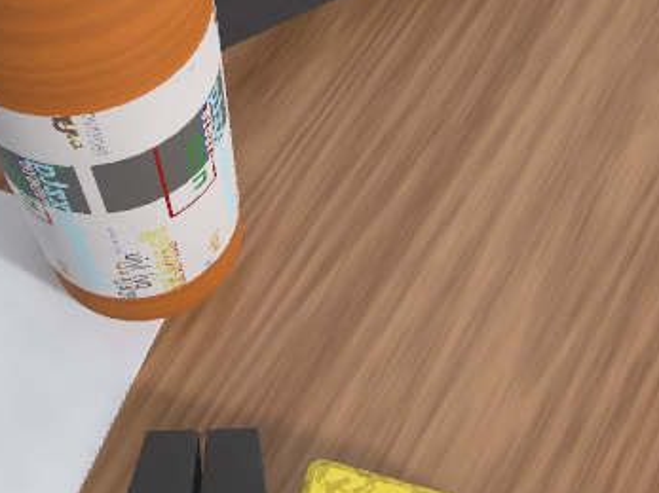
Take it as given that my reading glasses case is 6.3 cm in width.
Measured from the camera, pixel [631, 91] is 30.7 cm away.
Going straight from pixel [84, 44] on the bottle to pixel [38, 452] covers 12.5 cm.
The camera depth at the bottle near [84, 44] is 16.4 cm.
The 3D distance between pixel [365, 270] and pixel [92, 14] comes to 13.2 cm.
